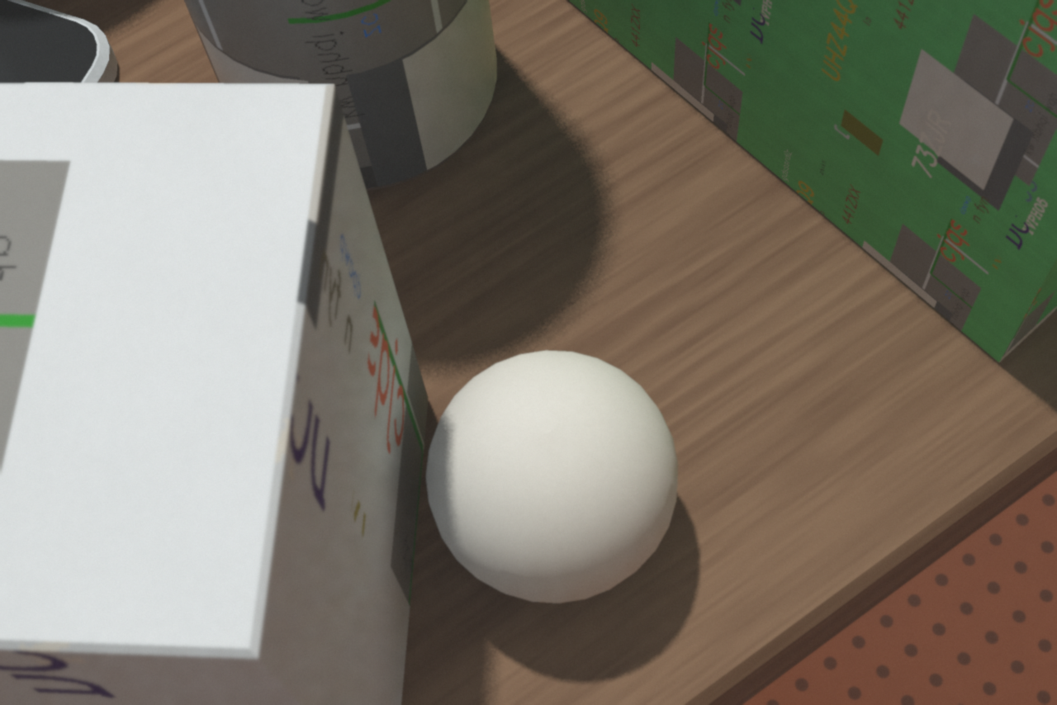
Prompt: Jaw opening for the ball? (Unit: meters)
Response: 0.038 metres

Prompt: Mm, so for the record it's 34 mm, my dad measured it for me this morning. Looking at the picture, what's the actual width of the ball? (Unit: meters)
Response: 0.034 metres

